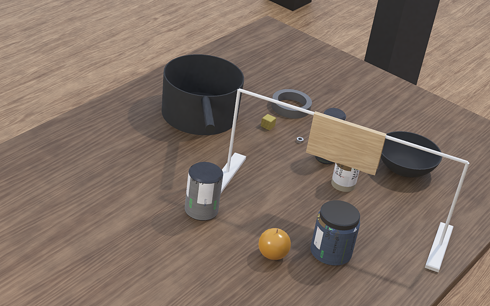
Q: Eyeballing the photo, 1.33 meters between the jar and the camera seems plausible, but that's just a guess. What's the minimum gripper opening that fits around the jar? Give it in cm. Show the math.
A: Distance from the camera ≈ 181.7 cm
Edge pixels: (314, 227), (356, 238)
Size in pixels = √((356 - 314)² + (238 - 227)²) = 43 px
Focal length ≈ 890 px
Actual size = distance from the camera × size in pixels / focal length = 181.7 × 43 / 890 = 8.8 cm
